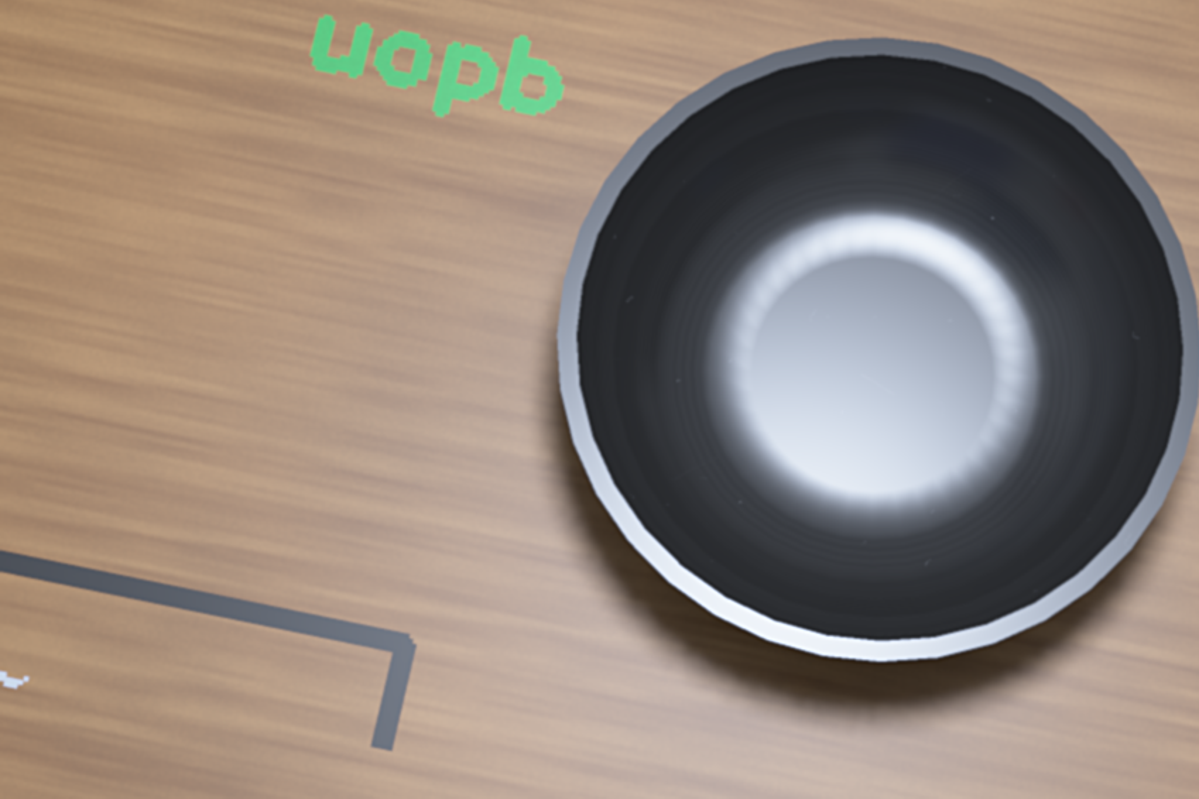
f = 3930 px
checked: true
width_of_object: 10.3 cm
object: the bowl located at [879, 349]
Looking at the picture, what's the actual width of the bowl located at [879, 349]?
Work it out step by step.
Physical size ≈ 10.3 cm (as stated)
No estimate is needed, so the answer is 10.3 cm.
